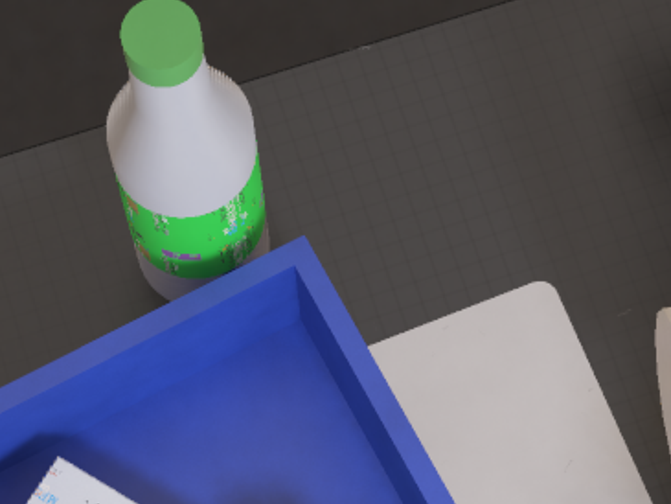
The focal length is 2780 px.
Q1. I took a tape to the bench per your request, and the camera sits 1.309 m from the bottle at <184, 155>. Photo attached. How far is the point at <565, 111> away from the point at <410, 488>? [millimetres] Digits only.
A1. 253

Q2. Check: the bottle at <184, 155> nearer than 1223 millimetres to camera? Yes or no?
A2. No.

